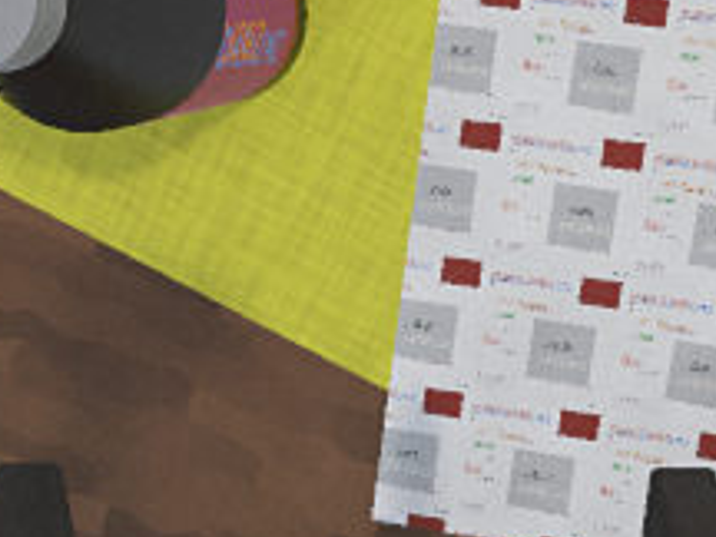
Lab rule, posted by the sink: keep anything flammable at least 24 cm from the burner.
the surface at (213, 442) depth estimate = 39 cm
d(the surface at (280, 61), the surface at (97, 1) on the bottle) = 12.3 cm
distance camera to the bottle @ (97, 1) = 20.5 cm
